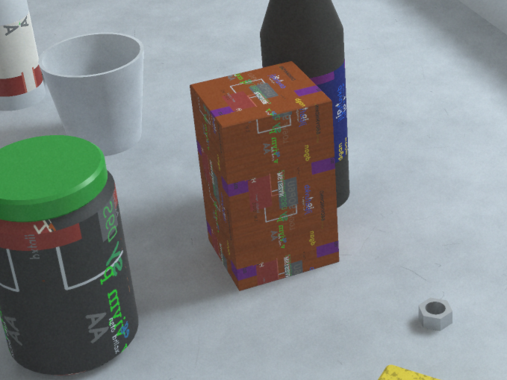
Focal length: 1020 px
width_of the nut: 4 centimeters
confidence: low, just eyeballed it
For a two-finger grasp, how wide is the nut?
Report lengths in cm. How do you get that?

Depth ≈ 65.1 cm
Opposite edges: (418, 313), (452, 313)
Size in the image = 452 - 418 = 34 px
Real size = depth * size in the image / focal length = 65.1 * 34 / 1020 = 2.2 cm
